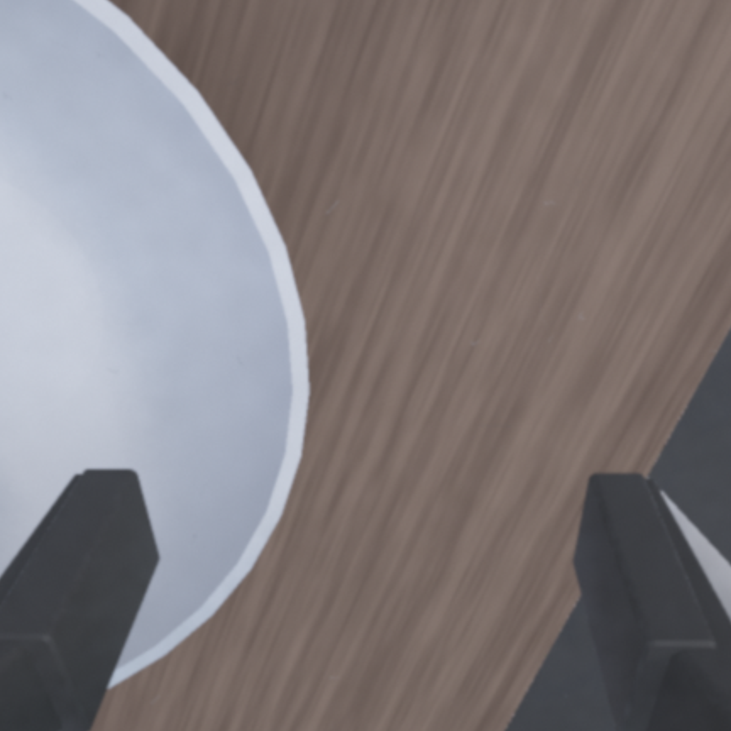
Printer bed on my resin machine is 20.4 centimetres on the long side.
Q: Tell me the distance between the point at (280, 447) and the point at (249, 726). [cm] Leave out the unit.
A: 13.7
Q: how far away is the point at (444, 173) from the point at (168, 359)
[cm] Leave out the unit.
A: 8.1
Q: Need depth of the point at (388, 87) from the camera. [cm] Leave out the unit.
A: 15.4
